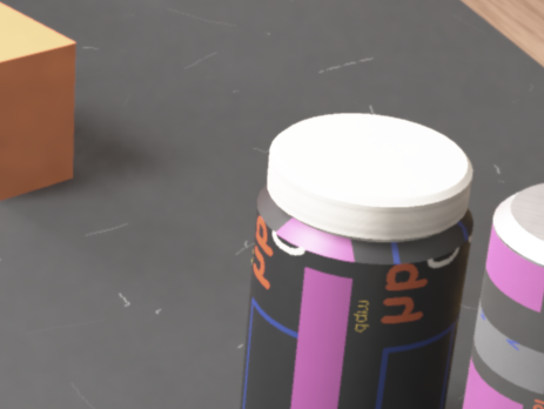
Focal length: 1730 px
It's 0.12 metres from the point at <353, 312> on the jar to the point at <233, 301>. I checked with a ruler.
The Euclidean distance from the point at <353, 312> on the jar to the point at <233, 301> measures 0.12 metres.
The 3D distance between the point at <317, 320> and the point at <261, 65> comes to 0.28 metres.
